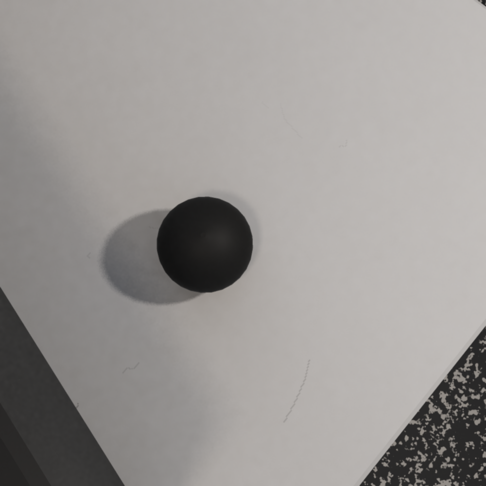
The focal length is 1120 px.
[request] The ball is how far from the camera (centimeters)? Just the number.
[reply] 44.3
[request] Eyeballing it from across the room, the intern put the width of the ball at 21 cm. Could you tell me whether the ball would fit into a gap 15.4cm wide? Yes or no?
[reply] Yes
